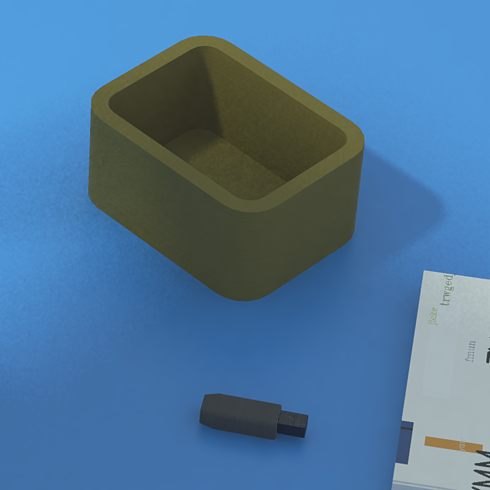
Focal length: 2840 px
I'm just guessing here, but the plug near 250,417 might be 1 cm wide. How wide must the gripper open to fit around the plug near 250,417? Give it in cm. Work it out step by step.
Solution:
Distance ≈ 121.1 cm
Endpoints: (250, 435), (257, 400)
Apparent span = √((257 − 250)² + (435 − 400)²) = 36 px
True span = distance × apparent span ÷ focal length = 121.1 × 36 ÷ 2840 = 1.5 cm
